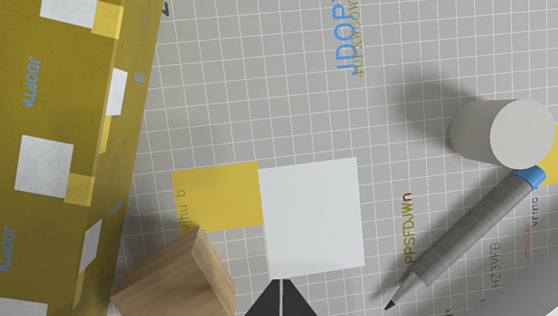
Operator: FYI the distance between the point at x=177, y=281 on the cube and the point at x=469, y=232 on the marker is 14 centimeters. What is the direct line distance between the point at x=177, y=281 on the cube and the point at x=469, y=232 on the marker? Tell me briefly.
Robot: It comes to 14 centimeters.
